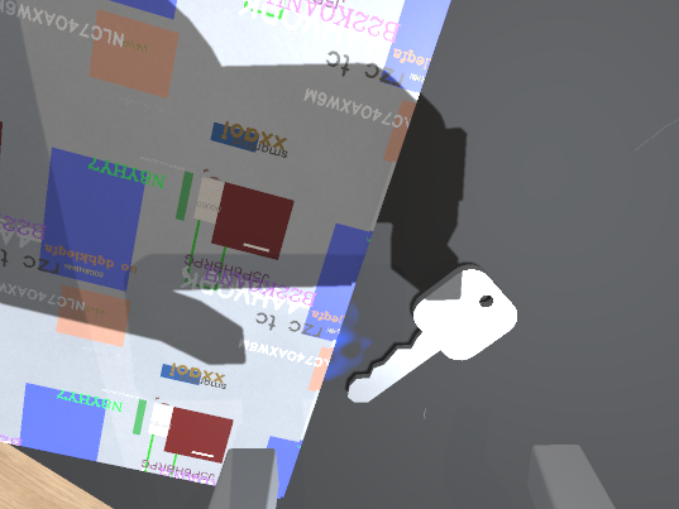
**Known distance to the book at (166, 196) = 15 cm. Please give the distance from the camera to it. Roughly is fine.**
15 cm.

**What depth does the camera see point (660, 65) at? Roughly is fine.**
Around 16 cm.

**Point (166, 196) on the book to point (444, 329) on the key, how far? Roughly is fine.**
Around 9 cm.

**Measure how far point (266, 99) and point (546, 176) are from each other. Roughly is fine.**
Around 8 cm.

